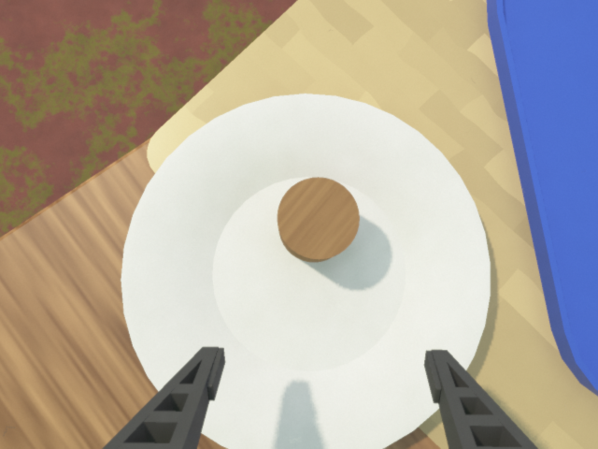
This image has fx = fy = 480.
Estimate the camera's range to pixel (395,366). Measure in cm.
18.7 cm
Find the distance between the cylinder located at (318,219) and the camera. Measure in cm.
16.9 cm
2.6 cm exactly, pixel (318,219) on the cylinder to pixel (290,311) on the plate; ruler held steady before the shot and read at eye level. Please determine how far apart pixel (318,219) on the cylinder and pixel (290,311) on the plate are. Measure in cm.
2.6 cm
